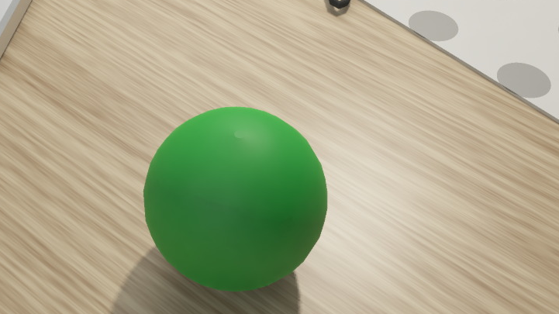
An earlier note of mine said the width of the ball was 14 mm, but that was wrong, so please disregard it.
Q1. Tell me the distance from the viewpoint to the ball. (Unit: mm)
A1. 208

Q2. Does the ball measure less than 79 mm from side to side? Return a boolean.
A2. True

